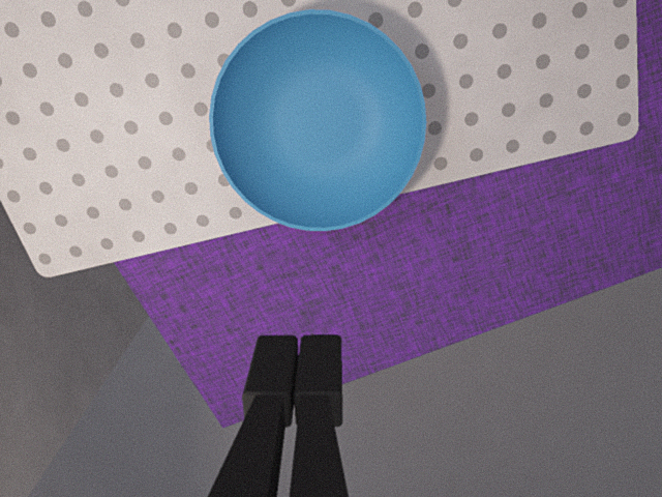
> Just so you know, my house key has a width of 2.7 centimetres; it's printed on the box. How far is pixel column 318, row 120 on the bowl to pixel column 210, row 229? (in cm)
13.9 cm
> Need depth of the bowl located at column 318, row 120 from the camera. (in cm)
42.2 cm
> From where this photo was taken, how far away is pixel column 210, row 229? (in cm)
46.2 cm
